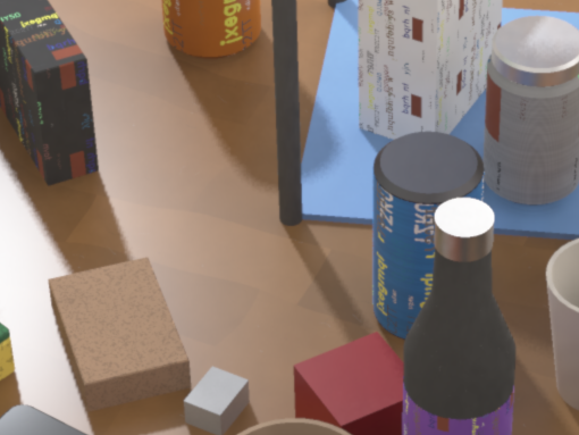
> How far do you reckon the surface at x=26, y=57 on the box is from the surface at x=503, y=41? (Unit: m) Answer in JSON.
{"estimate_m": 0.31}
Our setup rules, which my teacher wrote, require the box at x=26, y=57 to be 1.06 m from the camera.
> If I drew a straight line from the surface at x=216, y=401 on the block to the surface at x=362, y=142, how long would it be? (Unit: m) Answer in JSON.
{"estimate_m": 0.27}
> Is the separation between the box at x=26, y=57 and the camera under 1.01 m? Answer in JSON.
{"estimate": false}
